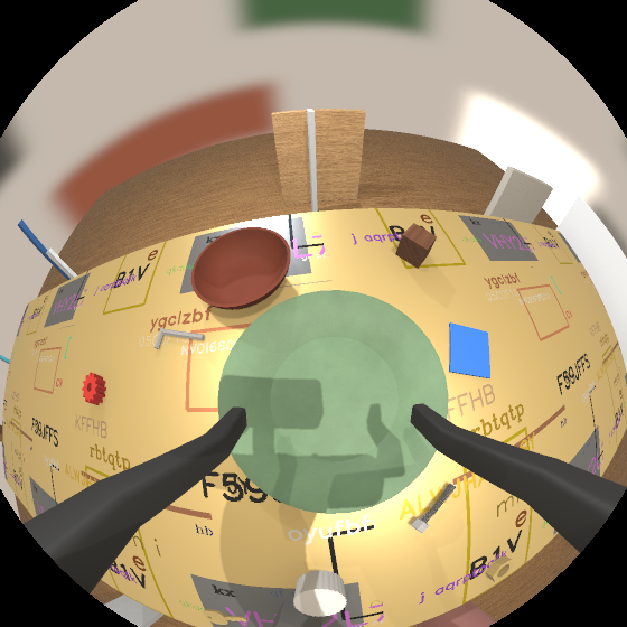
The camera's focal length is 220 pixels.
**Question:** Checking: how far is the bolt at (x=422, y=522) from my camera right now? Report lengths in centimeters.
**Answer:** 9.9 cm

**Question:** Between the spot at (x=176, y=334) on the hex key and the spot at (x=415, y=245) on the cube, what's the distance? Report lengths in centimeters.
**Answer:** 25.3 cm

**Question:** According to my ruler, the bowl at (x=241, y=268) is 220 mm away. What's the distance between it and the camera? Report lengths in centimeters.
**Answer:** 22 cm

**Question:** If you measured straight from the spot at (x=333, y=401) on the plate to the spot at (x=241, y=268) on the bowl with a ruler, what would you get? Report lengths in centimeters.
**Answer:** 15.7 cm

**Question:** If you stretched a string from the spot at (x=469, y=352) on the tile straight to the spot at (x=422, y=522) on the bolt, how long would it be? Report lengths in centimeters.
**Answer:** 15.1 cm

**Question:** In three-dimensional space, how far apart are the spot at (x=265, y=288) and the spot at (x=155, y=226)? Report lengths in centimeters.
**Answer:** 245.9 cm

